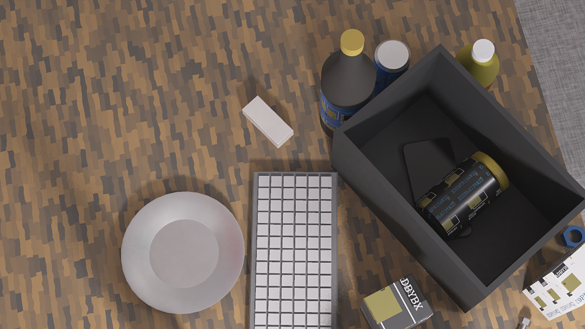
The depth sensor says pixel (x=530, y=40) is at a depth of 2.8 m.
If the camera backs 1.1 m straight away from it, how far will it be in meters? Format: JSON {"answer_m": 3.9}
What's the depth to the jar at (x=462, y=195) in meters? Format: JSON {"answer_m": 1.67}
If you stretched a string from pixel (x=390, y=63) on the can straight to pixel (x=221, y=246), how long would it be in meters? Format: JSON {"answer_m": 0.48}
